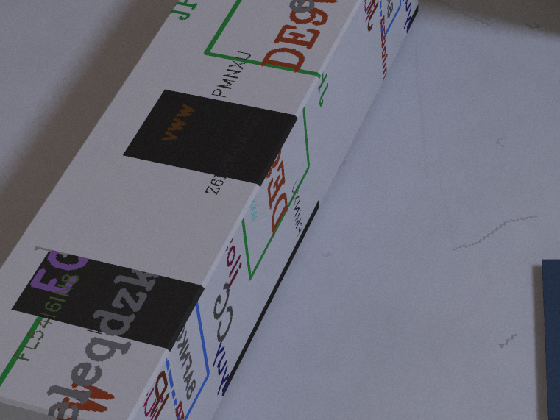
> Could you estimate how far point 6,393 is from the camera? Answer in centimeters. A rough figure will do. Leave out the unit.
34
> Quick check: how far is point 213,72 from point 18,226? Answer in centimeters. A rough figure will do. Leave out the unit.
7
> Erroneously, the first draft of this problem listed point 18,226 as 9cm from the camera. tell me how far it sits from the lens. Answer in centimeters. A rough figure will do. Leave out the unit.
43
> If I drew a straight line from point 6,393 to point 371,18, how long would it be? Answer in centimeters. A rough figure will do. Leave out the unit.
15
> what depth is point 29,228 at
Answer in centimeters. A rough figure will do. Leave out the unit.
38
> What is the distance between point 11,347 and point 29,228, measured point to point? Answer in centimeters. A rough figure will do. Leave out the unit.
4
